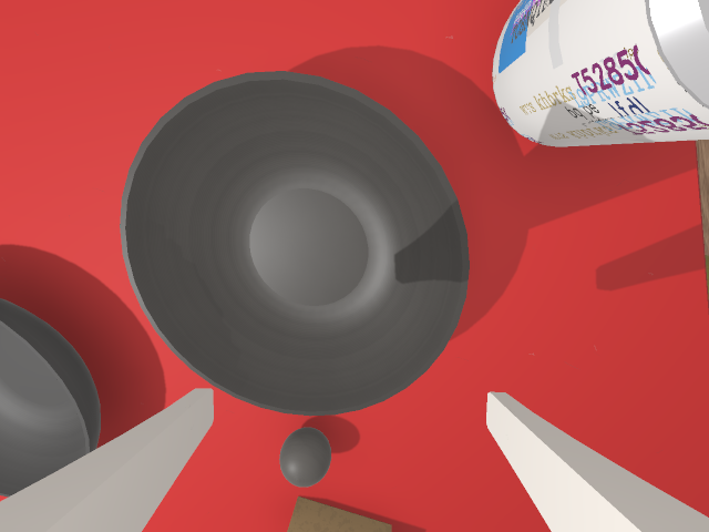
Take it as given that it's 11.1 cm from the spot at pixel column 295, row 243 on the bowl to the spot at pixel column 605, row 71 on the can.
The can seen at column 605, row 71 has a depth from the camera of 5.5 cm.
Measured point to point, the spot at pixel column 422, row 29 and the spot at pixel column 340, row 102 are 4.5 cm apart.
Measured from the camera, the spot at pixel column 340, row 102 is 9.4 cm away.
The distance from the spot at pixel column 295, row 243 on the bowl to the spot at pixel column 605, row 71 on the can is 11.1 cm.
